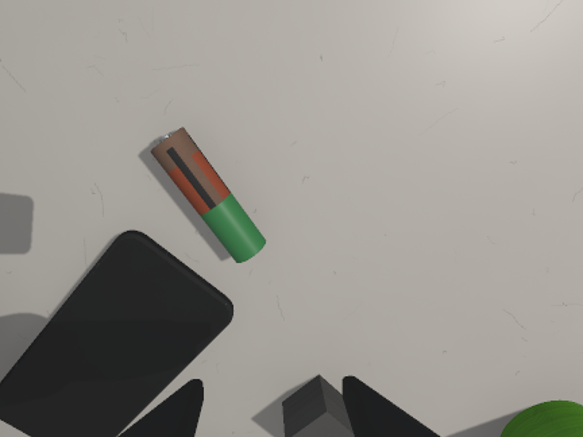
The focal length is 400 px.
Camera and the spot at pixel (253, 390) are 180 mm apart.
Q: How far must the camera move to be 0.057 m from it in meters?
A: 0.123 m
